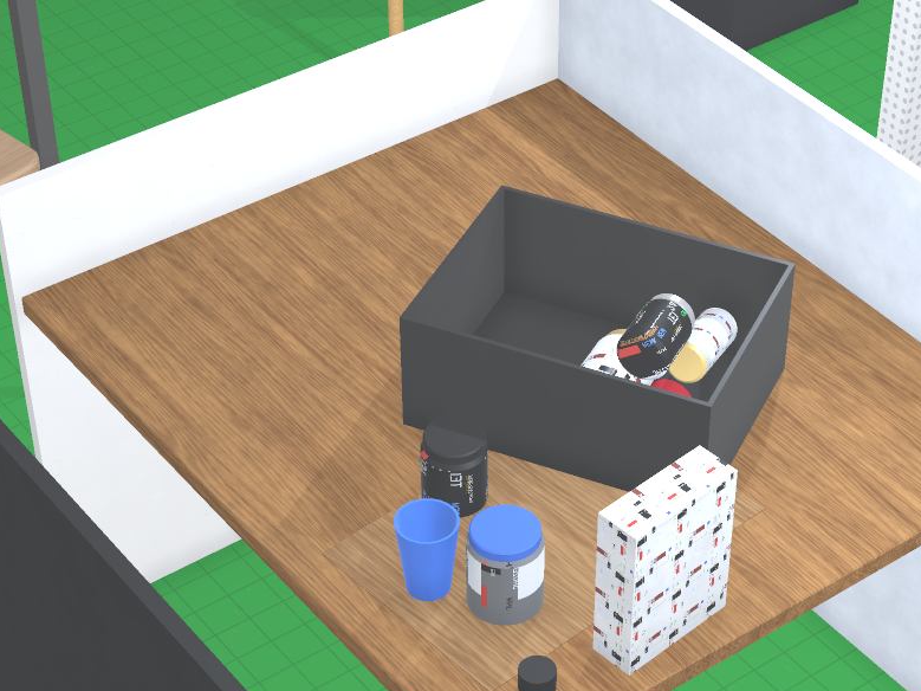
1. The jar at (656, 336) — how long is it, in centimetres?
around 11 centimetres
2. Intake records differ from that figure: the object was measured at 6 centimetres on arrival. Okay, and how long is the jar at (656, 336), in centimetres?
It's 6 centimetres long.
